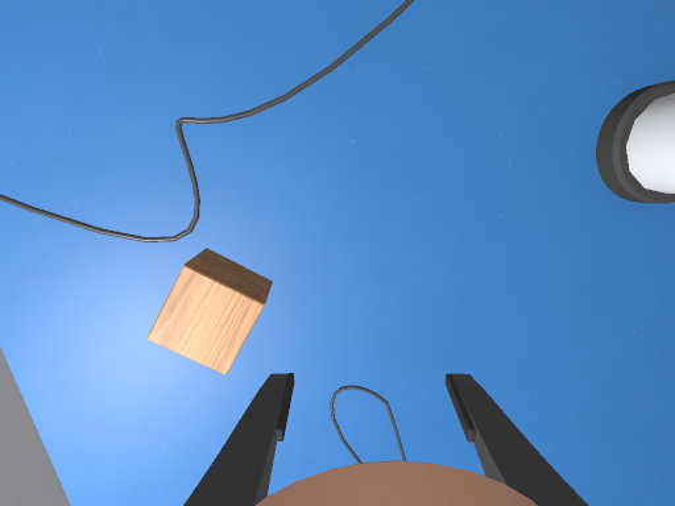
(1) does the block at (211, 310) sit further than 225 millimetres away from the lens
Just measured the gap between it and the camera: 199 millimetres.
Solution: no
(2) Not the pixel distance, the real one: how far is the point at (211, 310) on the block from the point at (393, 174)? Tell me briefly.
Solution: Straight line: 131 millimetres.
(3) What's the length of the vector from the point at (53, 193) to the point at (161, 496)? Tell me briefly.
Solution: I get 214 millimetres.
